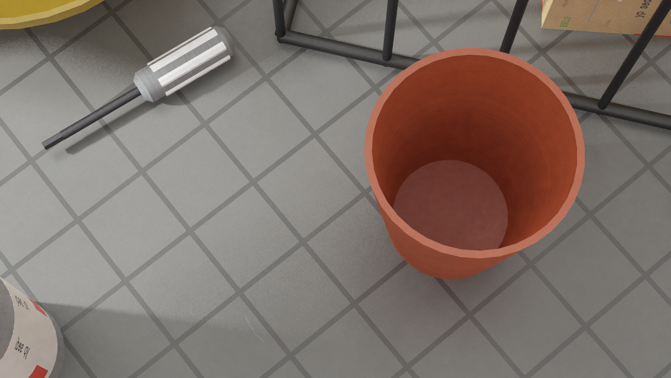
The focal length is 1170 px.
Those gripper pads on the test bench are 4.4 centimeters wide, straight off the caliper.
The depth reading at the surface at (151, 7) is 58.7 centimeters.
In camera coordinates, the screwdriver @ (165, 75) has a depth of 55.9 centimeters.
